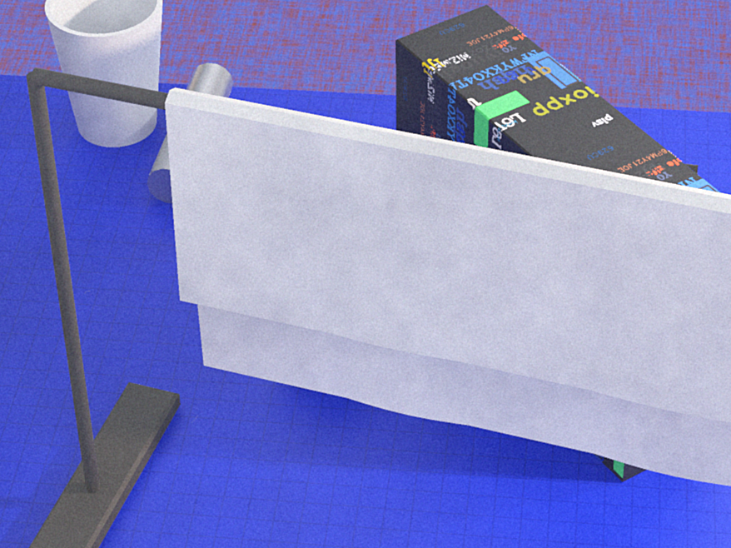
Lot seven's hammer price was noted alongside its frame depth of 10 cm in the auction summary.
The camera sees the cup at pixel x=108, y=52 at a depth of 128 cm.
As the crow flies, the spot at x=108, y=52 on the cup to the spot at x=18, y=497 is 30.1 cm.
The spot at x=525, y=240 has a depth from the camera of 88.9 cm.
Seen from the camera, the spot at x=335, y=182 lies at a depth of 90.4 cm.
